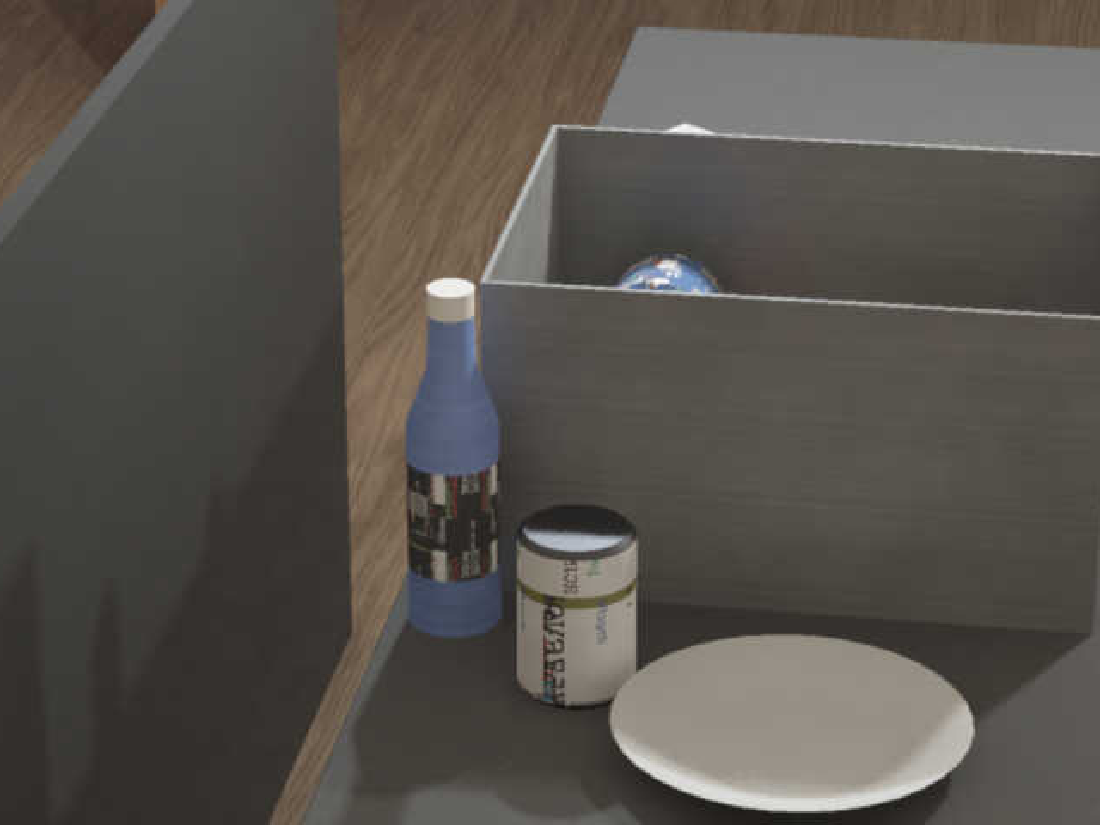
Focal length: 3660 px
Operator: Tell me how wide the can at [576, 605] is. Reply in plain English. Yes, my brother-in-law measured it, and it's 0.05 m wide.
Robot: 0.05 m wide.
